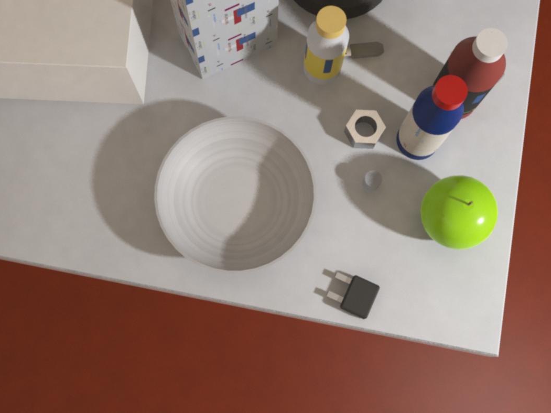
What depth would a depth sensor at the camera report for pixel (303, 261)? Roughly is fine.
About 74 cm
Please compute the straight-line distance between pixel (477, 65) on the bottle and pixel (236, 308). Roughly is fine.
About 104 cm
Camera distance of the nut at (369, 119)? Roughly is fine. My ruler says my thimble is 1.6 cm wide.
About 76 cm
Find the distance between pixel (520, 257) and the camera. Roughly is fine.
About 163 cm
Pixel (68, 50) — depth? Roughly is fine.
About 68 cm
